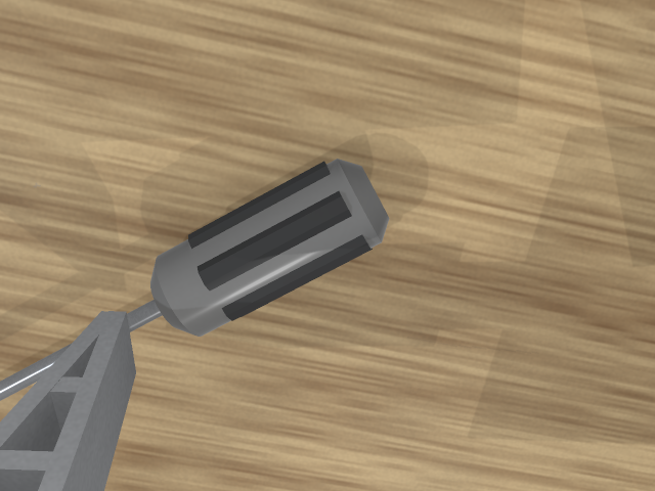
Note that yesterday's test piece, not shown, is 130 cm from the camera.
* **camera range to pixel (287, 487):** 14.8 cm
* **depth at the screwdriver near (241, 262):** 11.2 cm
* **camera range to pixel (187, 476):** 14.5 cm
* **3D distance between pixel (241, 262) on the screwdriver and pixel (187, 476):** 5.8 cm
